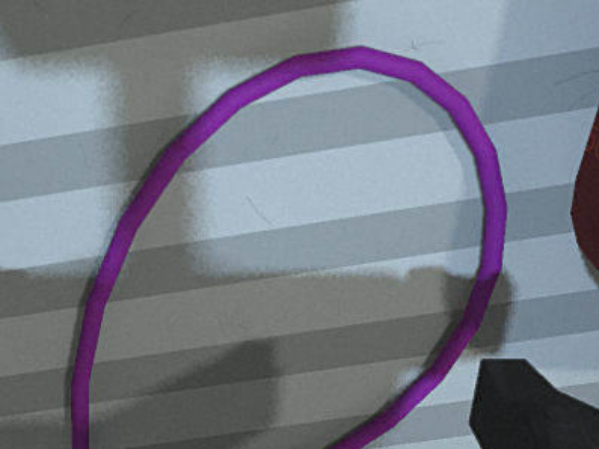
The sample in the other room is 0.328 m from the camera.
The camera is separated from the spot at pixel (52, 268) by 0.167 m.
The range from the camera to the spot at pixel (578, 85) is 0.161 m.
